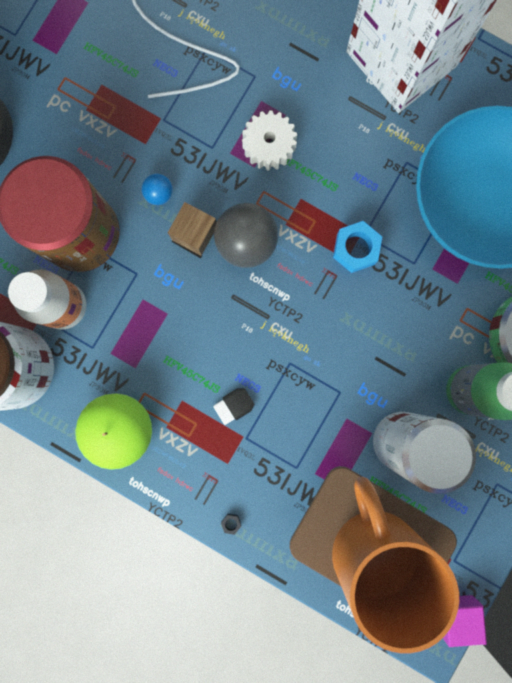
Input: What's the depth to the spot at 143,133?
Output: Along the camera's viewing axis, the spot at 143,133 is 638 millimetres out.
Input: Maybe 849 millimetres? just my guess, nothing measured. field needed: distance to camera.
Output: The distance between the lens and the spot at 143,133 is 638 millimetres.
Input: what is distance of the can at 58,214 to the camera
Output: Seen from the camera, the can at 58,214 lies at a depth of 522 millimetres.
